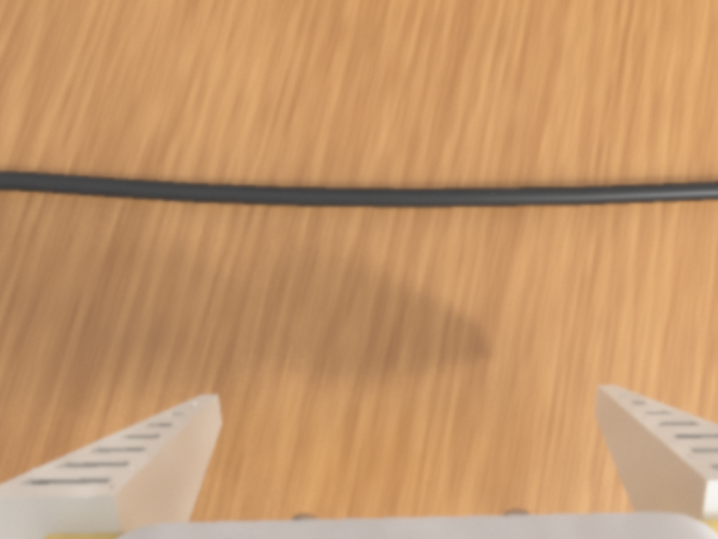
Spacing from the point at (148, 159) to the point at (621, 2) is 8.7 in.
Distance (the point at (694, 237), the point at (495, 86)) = 4.2 in.
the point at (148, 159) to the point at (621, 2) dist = 8.7 in.
